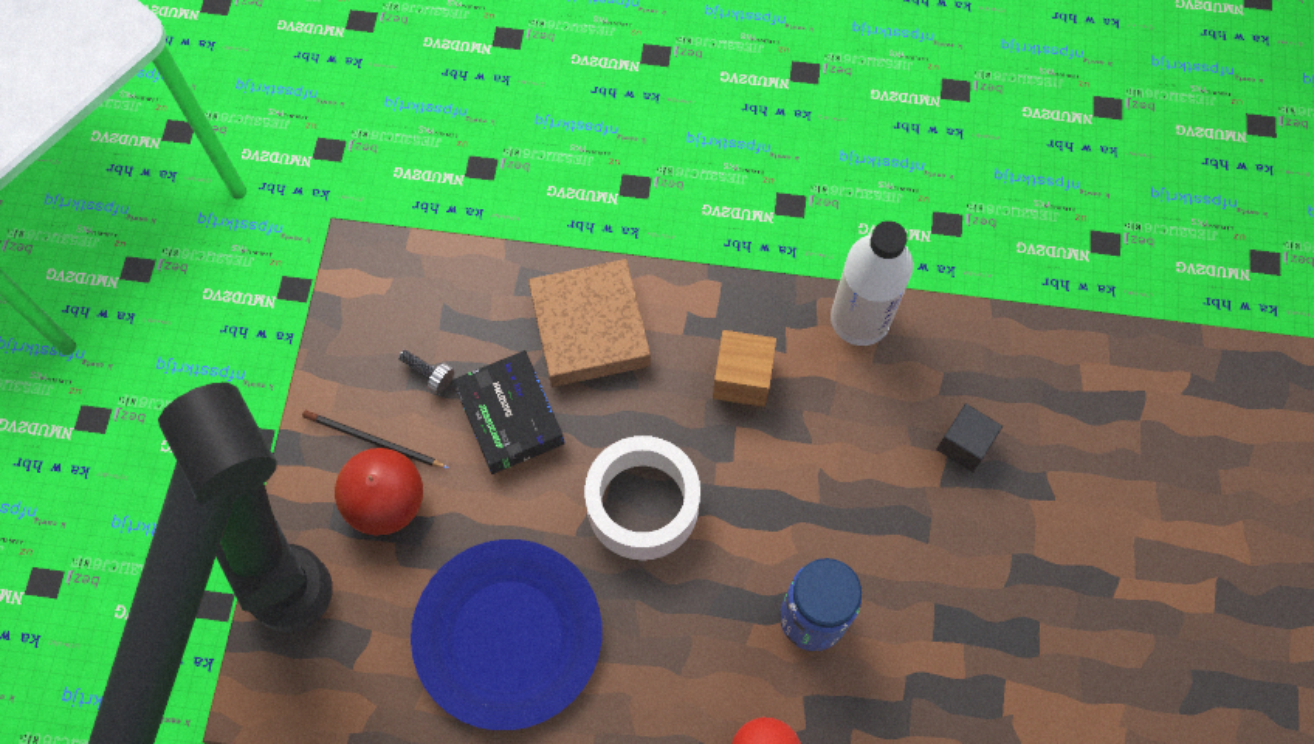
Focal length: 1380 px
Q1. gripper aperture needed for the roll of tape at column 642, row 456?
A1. ~0.1 meters

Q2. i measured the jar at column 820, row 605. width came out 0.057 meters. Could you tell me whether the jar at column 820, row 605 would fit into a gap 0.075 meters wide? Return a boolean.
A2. True

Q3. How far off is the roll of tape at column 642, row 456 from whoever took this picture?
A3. ~1.258 meters

